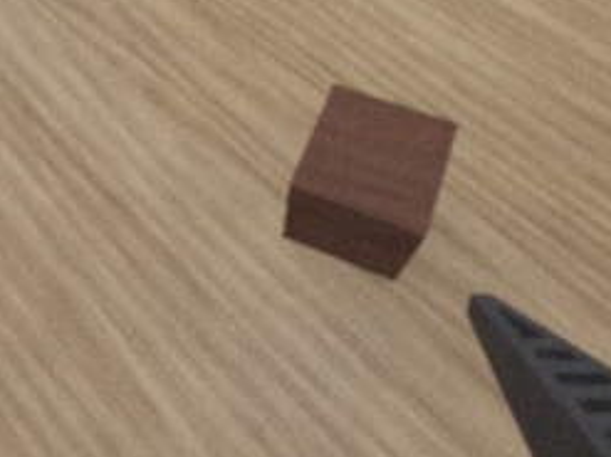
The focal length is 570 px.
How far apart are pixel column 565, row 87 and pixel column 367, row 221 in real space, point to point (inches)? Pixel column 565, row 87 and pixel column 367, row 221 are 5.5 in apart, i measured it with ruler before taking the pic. 5.5 in
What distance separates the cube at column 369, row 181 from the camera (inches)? 7.3 in
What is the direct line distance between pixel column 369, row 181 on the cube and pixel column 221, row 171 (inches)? 2.9 in
